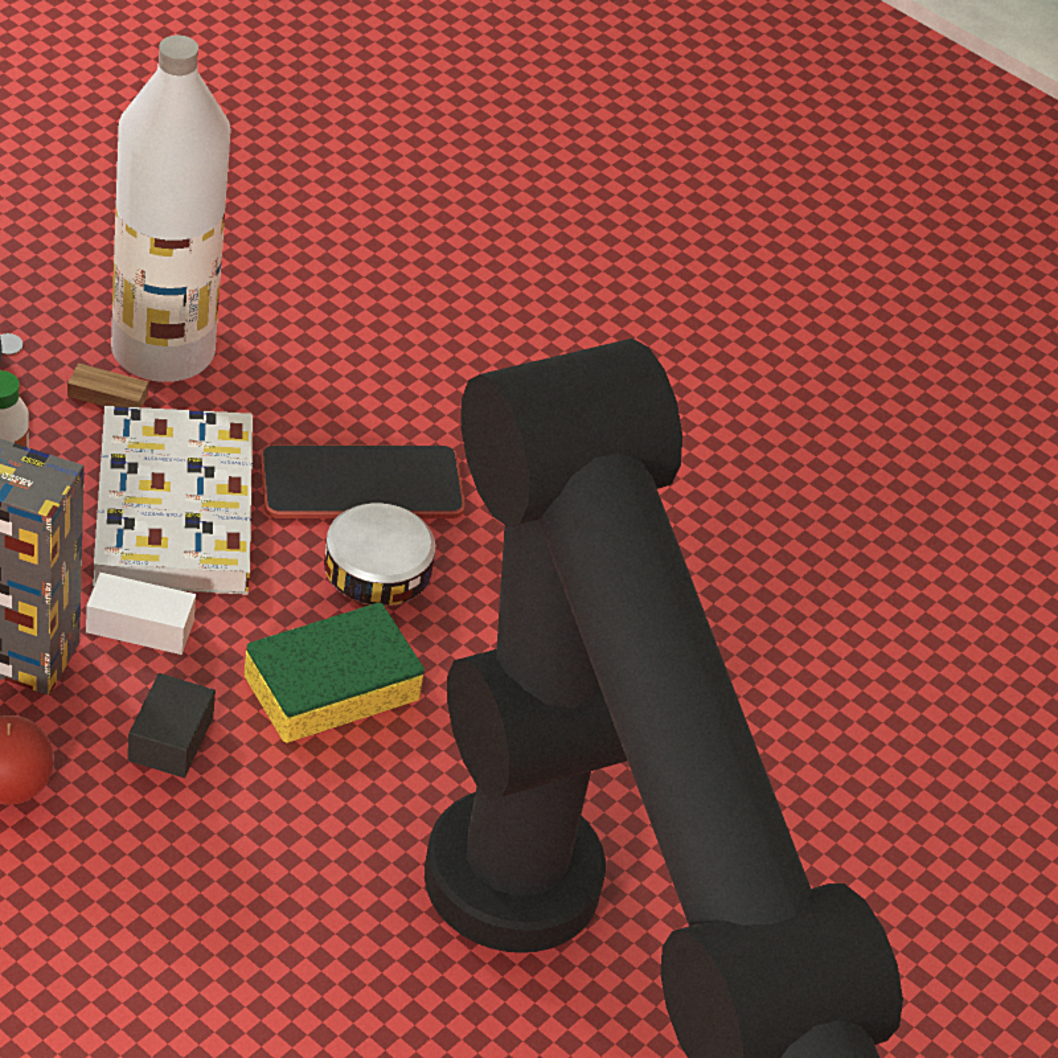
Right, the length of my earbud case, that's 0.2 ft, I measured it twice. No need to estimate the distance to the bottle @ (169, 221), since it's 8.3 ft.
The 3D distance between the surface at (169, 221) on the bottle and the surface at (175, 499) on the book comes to 0.8 ft.
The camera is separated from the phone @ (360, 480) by 8.5 ft.
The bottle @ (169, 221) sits 8.3 ft from the camera.
